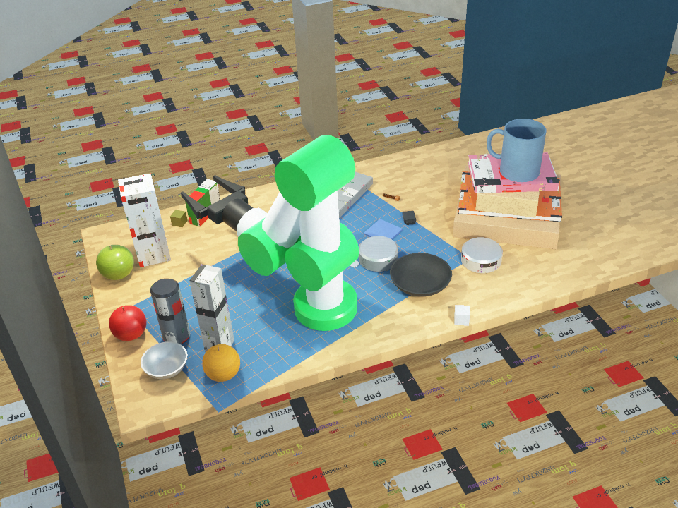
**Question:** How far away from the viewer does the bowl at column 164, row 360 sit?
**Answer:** Depth: 4.7 feet.

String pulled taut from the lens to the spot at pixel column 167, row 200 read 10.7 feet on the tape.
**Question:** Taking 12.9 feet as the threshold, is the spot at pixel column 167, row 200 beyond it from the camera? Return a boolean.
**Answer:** False

